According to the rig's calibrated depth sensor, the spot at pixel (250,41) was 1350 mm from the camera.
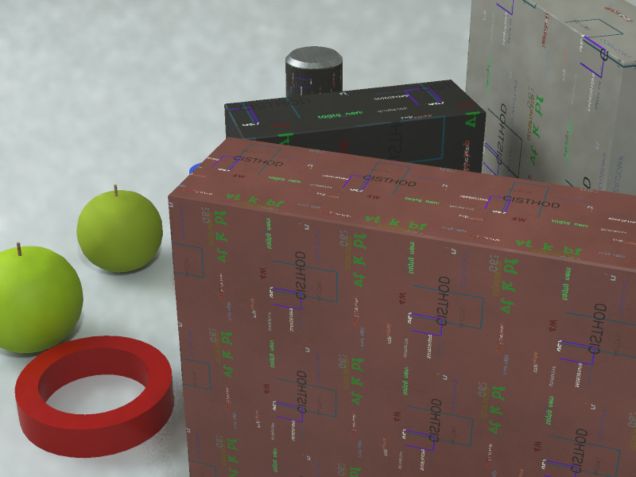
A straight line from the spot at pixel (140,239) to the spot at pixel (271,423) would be 427 mm long.
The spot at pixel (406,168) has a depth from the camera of 415 mm.
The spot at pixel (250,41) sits 1350 mm from the camera.
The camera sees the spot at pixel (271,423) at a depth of 434 mm.
